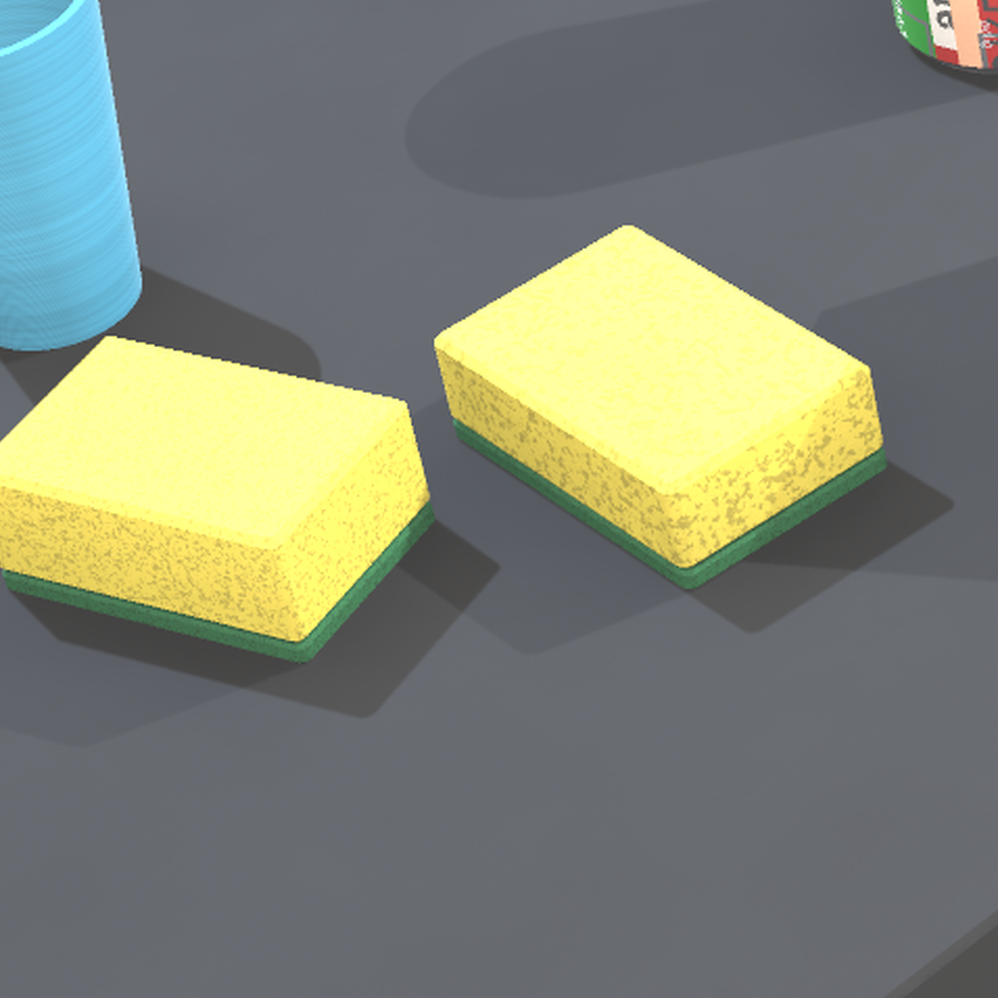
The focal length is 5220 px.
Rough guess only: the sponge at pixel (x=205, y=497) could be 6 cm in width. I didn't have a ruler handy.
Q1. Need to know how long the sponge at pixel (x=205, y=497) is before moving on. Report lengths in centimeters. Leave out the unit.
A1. 11

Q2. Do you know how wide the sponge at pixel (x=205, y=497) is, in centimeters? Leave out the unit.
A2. 7

